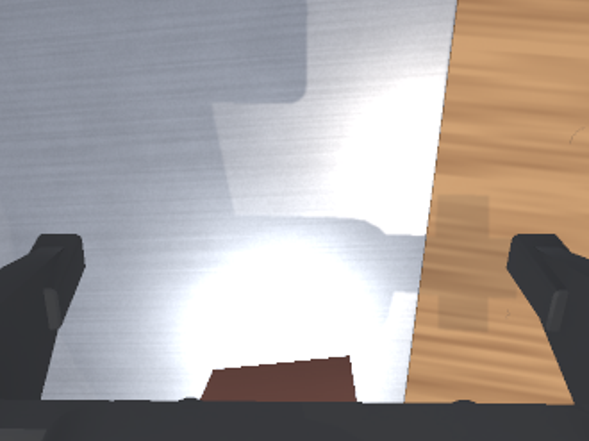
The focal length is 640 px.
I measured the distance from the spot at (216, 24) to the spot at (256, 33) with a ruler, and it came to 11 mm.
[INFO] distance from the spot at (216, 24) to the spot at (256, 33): 11 mm
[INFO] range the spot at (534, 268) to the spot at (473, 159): 51 mm
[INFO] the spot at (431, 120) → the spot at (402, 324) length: 55 mm
